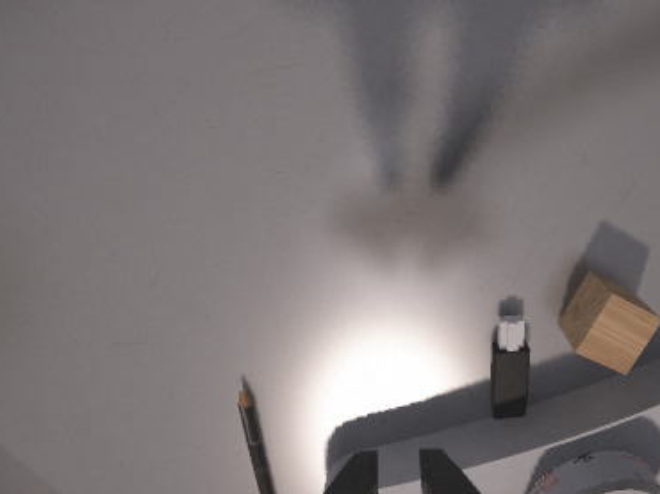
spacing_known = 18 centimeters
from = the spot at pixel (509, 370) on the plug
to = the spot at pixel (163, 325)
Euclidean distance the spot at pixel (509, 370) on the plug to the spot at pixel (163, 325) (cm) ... 18
